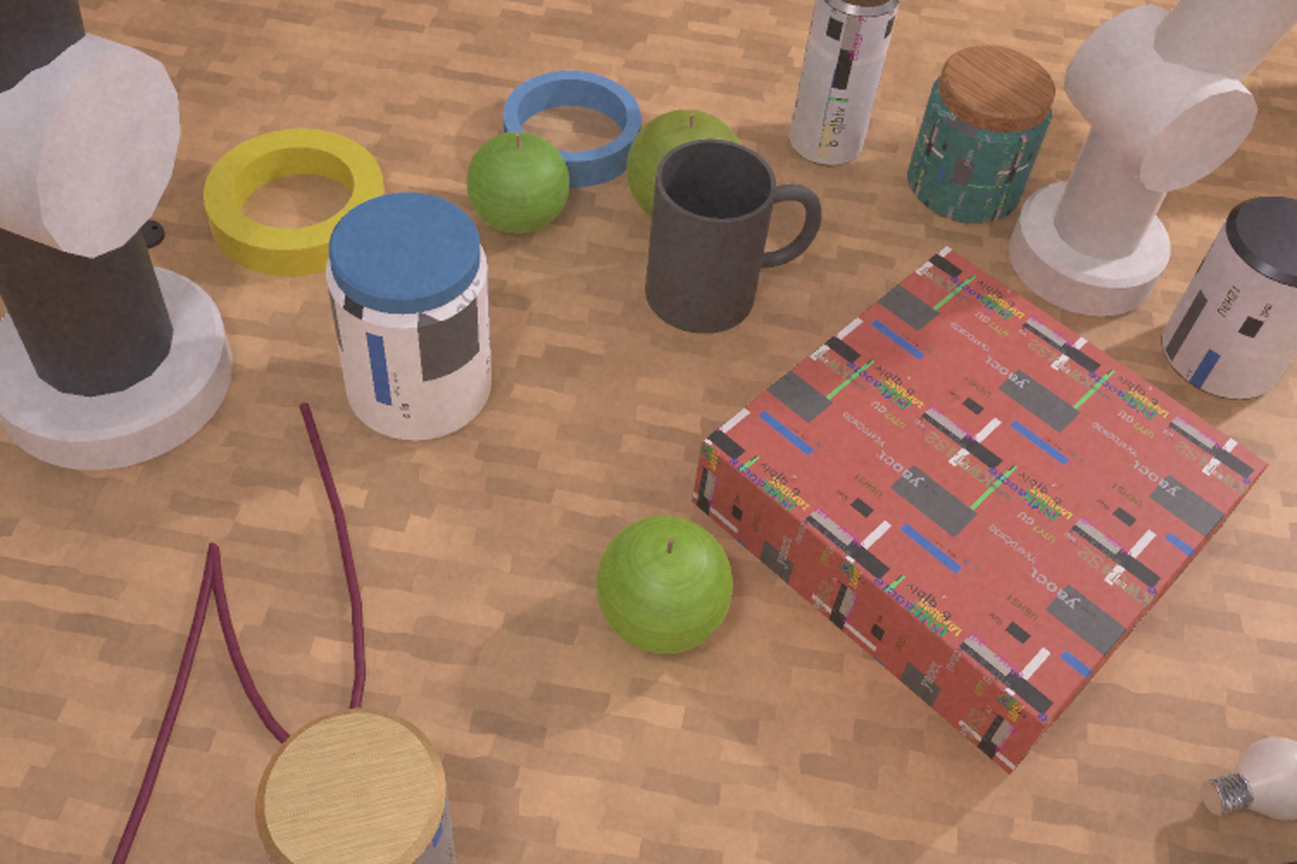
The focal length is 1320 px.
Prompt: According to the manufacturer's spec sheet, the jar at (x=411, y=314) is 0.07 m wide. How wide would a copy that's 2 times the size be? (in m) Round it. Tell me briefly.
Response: That would be 0.14 m.

